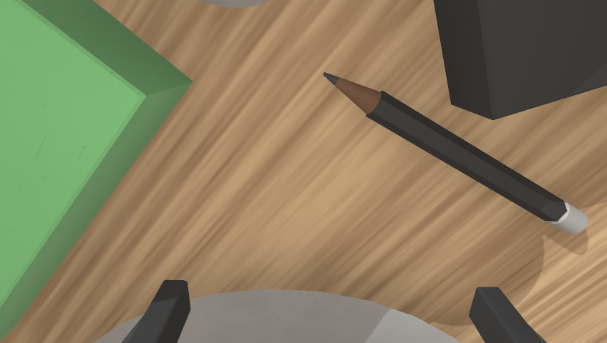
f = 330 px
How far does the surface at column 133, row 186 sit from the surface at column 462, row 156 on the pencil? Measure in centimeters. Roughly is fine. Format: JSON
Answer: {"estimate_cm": 12}
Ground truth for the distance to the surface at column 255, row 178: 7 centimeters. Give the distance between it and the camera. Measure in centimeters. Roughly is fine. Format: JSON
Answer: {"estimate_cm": 7}
